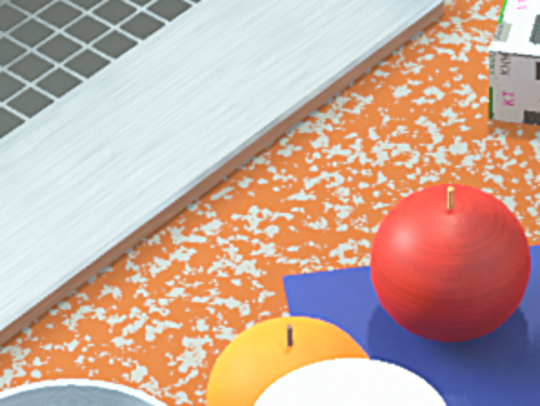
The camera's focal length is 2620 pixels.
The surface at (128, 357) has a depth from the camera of 113 cm.
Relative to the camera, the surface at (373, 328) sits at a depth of 113 cm.
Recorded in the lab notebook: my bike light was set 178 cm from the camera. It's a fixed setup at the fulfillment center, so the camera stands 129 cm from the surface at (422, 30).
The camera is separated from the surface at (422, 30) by 129 cm.
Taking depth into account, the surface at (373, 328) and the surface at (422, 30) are 21 cm apart.
